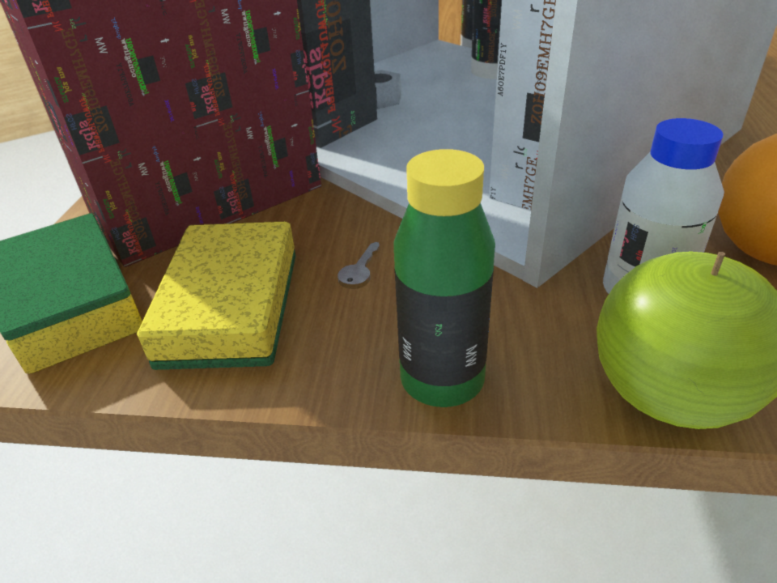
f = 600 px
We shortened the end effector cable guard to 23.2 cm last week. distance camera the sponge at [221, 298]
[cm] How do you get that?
True size ≈ 7.2 cm
Opposite edges: (153, 298), (288, 293)
Size in the image = sqrt((288 - 153)^2 + (298 - 293)^2) = 135 px
Distance from the camera = focal length * true size / size in the image = 600 * 7.2 / 135 = 32.0 cm
